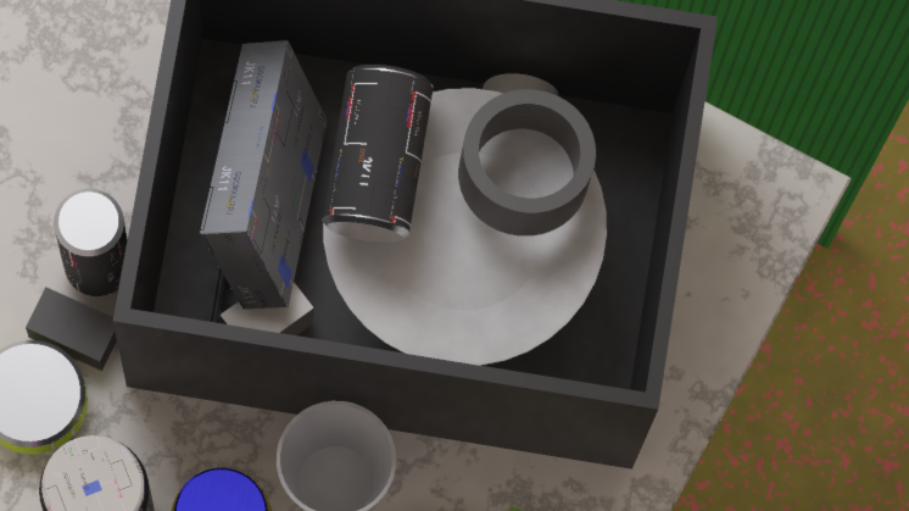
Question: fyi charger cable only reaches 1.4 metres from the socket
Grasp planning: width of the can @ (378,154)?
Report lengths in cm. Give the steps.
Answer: Distance from the camera ≈ 281.3 cm
Opposite edges: (335, 146), (421, 160)
Size in pixels = √((421 − 335)² + (160 − 146)²) = 87 px
Focal length ≈ 3770 px
Actual size = distance from the camera × size in pixels ÷ focal length = 281.3 × 87 ÷ 3770 = 6.5 cm
